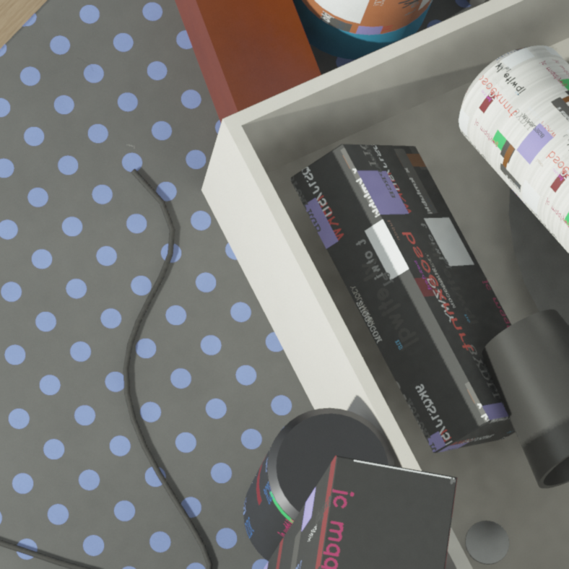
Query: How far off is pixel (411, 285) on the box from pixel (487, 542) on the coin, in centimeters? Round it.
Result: 16 cm
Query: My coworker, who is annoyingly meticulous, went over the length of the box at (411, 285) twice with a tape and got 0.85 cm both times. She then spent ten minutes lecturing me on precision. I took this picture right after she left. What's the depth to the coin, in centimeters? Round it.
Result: 151 cm
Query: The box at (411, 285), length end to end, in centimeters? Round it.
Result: I think there's been a mix-up: it looks like 18 cm, not 0.85 cm.
